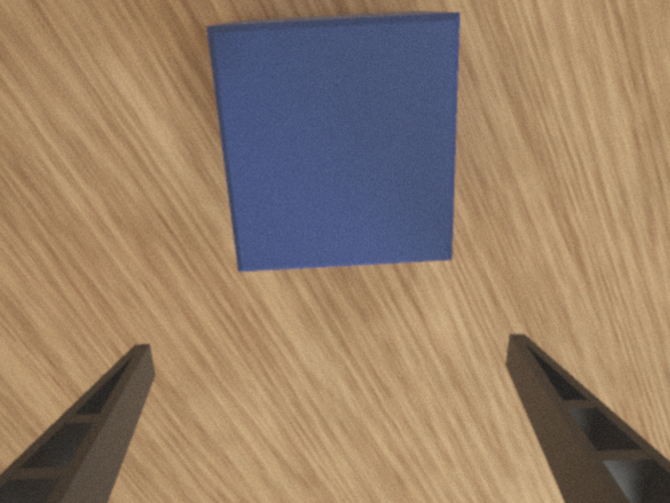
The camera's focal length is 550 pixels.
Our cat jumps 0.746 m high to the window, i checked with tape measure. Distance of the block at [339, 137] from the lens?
0.092 m.

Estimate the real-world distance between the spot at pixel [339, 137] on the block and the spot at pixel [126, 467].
0.139 m.

